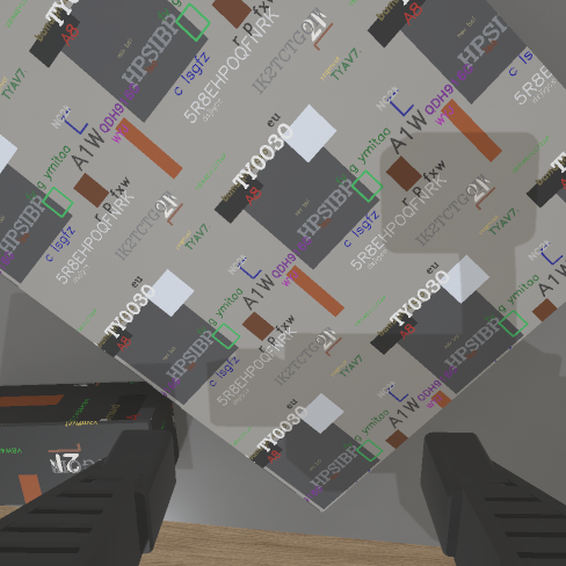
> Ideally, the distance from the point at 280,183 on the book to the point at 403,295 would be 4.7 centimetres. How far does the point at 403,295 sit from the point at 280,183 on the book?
approx 5.5 centimetres
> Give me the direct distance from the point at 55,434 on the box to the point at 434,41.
They're about 17.6 centimetres apart.
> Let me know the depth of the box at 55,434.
Its depth is about 17.7 centimetres.
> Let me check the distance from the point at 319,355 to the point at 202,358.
That's roughly 4.1 centimetres.
